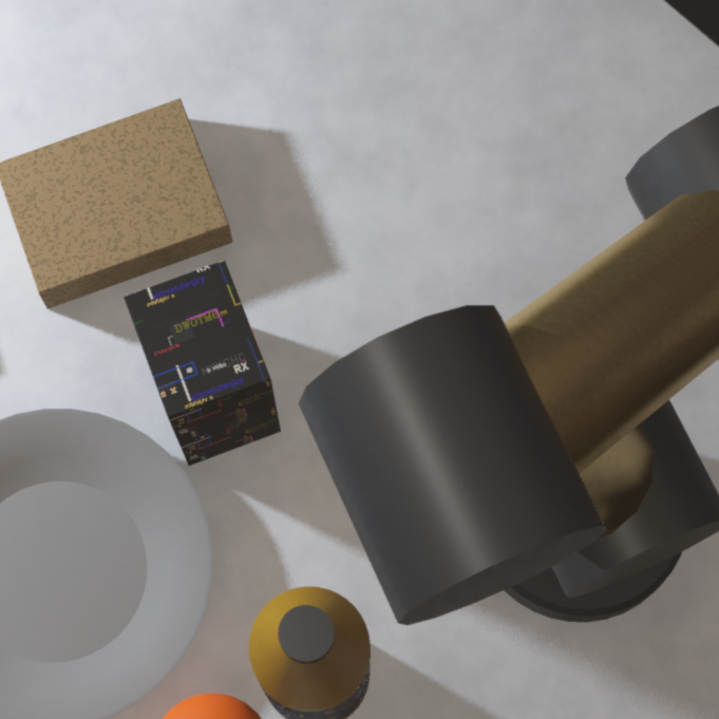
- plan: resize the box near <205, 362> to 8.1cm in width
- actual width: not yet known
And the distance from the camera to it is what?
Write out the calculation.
Actual size ≈ 6.5 cm
Edges: (154, 382), (256, 344)
Size in pixels = sqrt((256 - 154)^2 + (382 - 344)^2) = 109 px
Focal length ≈ 1730 px
Distance from the camera = focal length * actual size / size in pixels = 1730 * 6.5 / 109 = 103.2 cm
